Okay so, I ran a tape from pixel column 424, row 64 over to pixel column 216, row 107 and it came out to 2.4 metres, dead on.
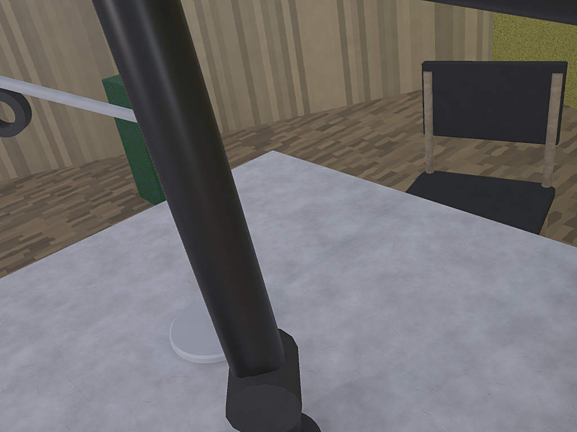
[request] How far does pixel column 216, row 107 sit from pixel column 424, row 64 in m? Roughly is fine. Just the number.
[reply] 2.4
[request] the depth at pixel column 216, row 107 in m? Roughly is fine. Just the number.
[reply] 3.89
